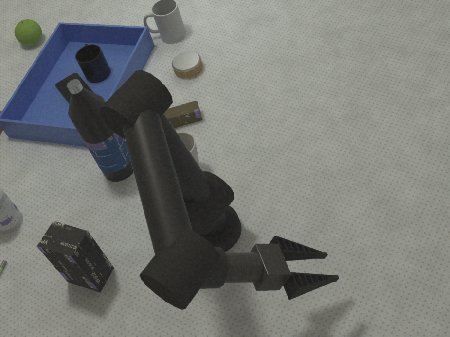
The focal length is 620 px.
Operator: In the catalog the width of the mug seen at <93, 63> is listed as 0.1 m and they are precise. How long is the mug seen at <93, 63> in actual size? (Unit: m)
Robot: Roughly 0.16 m.
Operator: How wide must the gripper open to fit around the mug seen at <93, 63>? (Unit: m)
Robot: 0.1 m.
